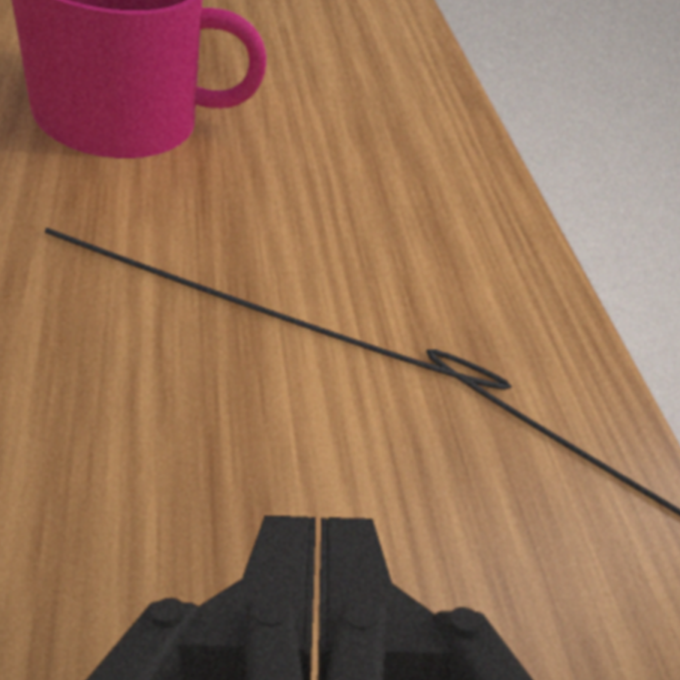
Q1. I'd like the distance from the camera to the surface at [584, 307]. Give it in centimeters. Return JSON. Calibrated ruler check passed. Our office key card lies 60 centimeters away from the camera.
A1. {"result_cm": 33.8}

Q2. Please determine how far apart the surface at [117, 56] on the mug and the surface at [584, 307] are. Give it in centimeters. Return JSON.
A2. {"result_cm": 27.5}

